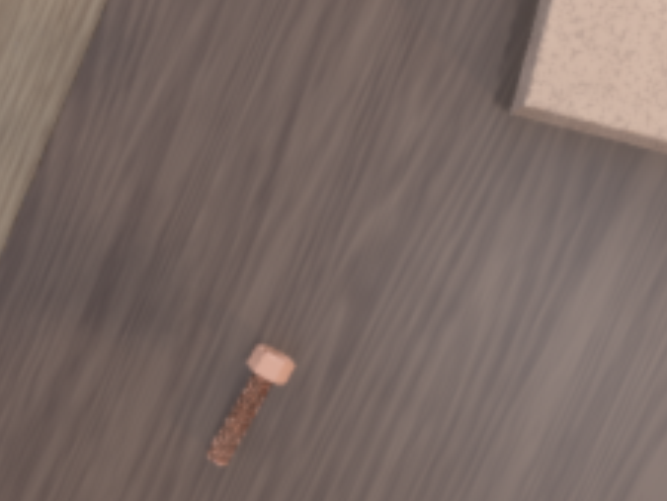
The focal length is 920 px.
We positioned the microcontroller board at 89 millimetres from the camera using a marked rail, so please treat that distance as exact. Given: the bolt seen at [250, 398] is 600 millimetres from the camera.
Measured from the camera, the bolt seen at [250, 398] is 600 millimetres away.
